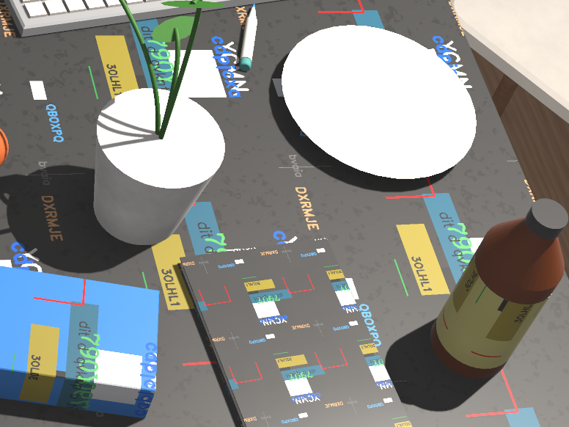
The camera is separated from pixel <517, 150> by 291 cm.
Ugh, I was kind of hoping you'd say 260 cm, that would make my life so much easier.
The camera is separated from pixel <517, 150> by 291 cm.
